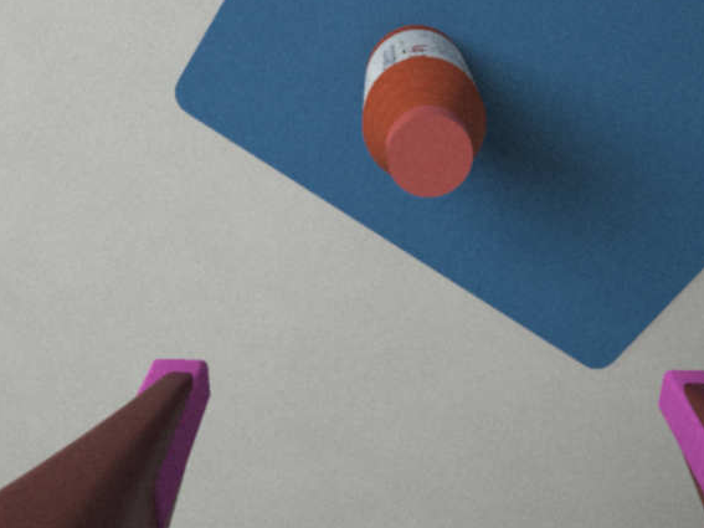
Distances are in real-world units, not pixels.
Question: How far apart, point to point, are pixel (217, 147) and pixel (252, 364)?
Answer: 13.3 cm

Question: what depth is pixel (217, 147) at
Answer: 41.8 cm

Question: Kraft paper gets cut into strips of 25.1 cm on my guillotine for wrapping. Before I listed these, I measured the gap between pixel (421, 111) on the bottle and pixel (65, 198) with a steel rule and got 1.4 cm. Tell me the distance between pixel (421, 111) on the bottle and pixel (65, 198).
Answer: It looks closer to 23.8 cm, so I'd double-check that 1.4 cm.

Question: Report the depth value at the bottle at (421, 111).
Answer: 27.7 cm

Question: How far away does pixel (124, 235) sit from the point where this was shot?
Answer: 44.1 cm

